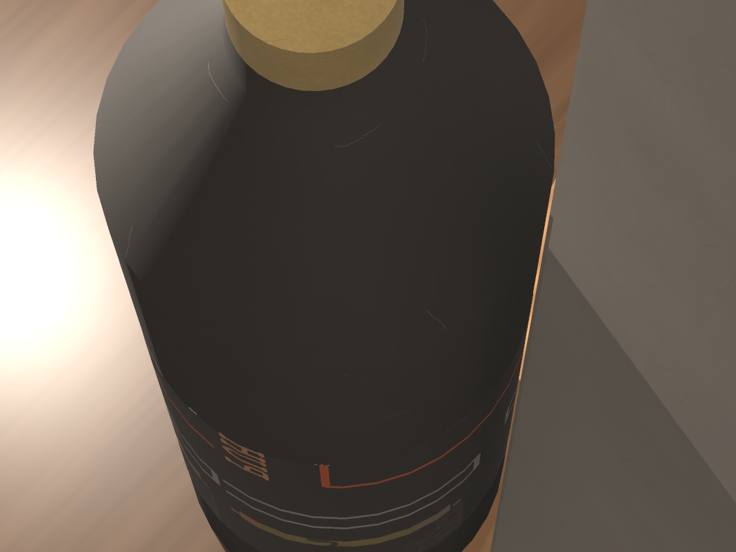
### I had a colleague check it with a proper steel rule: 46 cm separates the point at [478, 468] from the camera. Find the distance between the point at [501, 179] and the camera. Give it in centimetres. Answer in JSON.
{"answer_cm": 34.8}

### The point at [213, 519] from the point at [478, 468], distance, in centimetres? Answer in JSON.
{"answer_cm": 7.2}

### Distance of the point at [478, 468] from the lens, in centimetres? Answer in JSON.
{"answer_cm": 46}

